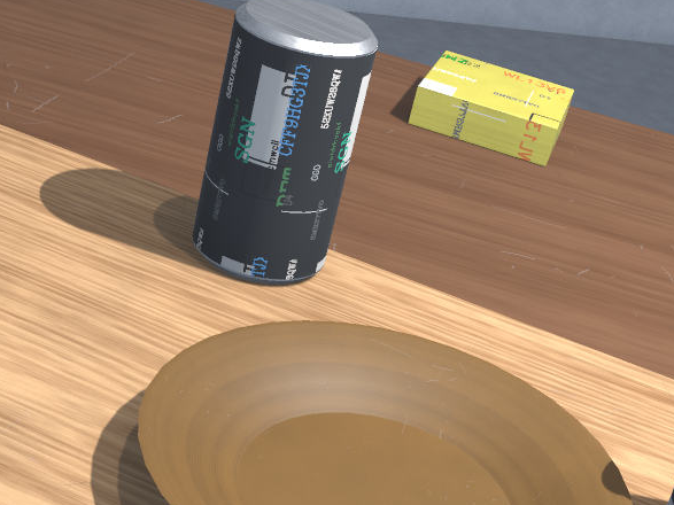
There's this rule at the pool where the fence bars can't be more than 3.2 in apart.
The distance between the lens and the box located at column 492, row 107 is 35.2 in.
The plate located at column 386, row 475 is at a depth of 21.9 in.
